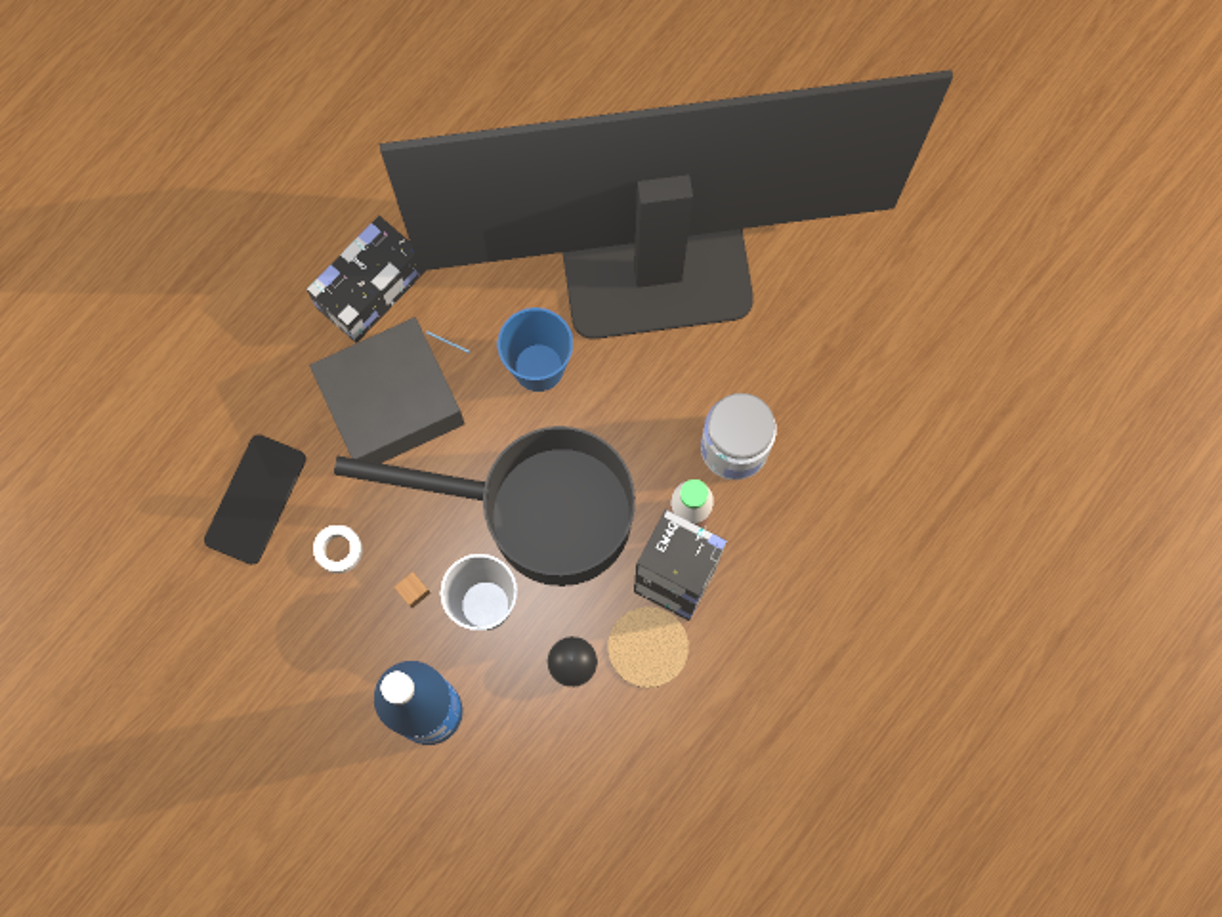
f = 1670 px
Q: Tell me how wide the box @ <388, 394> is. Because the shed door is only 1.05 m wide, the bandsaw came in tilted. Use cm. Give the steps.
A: Depth ≈ 191.9 cm
Edge pixels: (335, 418), (439, 370)
Size in the image = sqrt((439 - 335)^2 + (418 - 370)^2) = 115 px
Real size = depth * size in the image / focal length = 191.9 * 115 / 1670 = 13.2 cm
